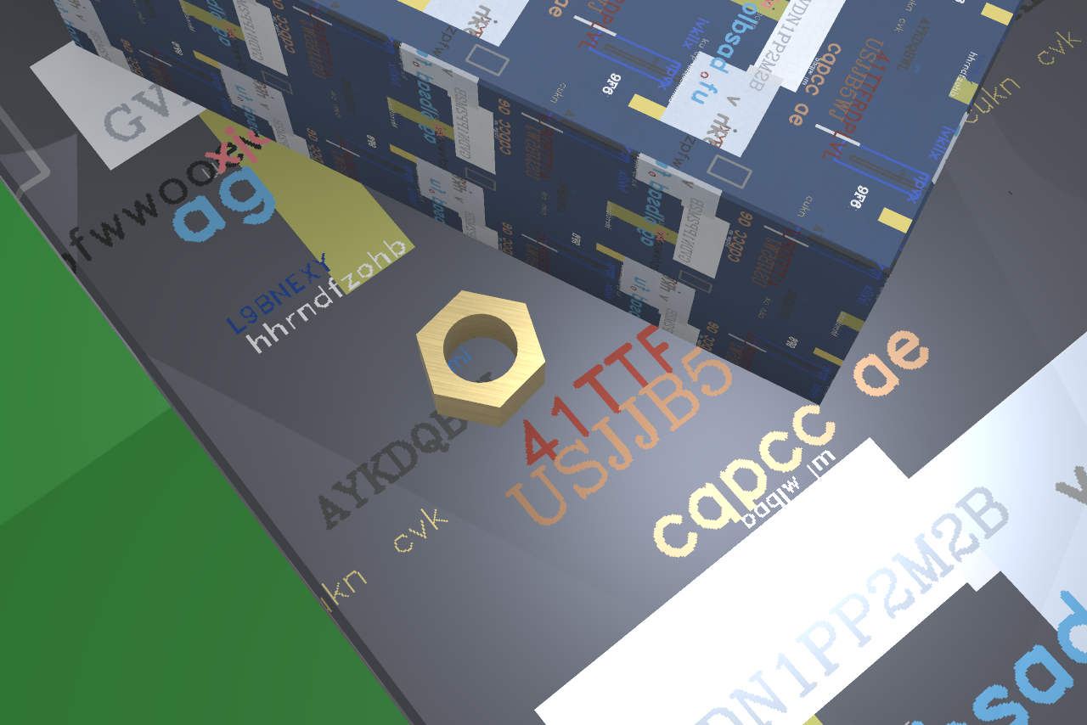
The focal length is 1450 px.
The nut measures 2.6 cm across.
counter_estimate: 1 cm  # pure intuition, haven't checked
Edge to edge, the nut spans 2.6 cm.
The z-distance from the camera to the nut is 33.2 cm.
